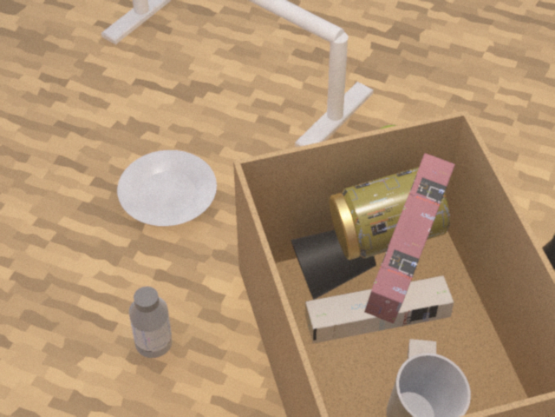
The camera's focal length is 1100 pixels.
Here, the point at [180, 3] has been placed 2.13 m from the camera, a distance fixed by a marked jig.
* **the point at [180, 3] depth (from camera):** 2.13 m
